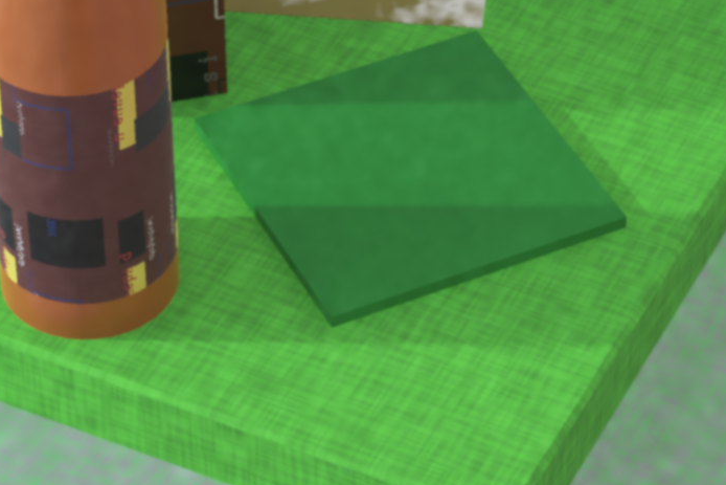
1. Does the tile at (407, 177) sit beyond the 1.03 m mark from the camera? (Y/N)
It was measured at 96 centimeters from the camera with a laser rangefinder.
N.
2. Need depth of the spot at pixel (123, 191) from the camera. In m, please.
The camera is 0.89 m from the spot at pixel (123, 191).
